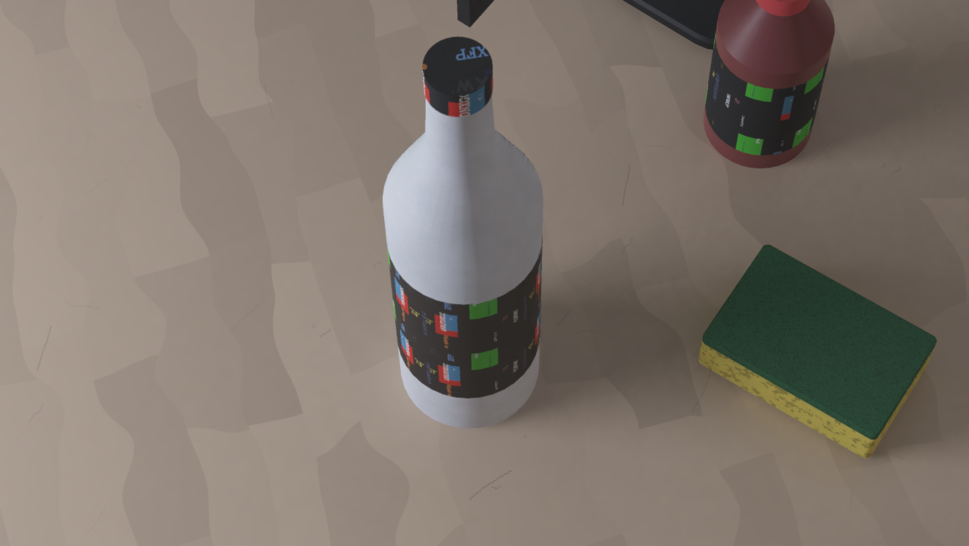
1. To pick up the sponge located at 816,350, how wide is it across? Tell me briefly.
The sponge located at 816,350 measures 75 mm across.
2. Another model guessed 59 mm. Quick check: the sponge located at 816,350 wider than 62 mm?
yes
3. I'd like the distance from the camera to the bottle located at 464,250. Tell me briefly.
The range from the camera to the bottle located at 464,250 is 1006 mm.
